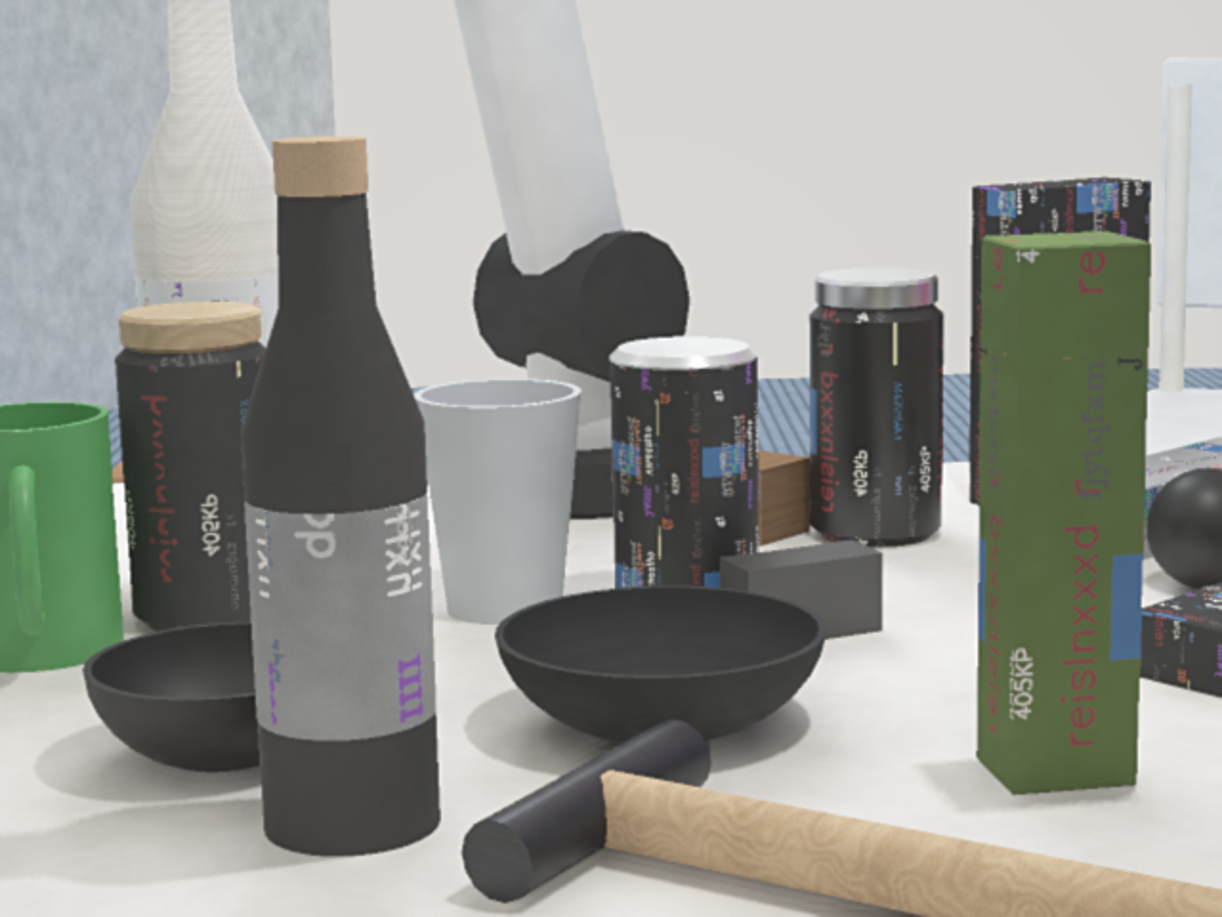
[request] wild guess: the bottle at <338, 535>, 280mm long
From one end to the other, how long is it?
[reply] ~232mm
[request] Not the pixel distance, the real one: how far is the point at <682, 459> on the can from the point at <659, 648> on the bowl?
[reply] ~100mm
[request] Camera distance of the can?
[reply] ~947mm
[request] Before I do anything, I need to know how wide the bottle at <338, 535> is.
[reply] ~58mm
